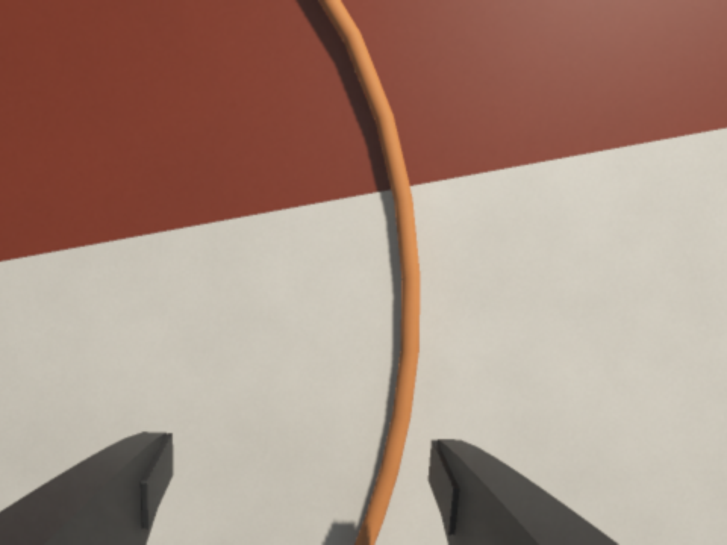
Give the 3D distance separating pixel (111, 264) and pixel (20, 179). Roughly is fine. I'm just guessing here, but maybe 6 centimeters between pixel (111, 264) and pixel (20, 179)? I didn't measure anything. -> 4 centimeters
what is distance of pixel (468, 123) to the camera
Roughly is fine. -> 17 centimeters
